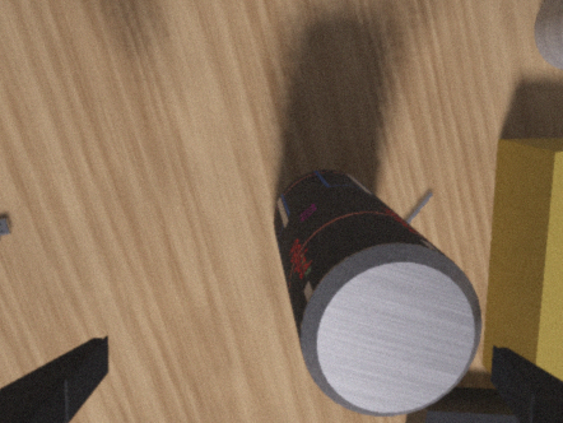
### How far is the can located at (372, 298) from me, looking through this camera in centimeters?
14.7cm

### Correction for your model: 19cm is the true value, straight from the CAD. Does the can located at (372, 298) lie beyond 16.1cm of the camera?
yes

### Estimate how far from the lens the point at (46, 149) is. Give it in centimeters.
33.8cm

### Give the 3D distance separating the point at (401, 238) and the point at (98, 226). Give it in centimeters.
22.3cm

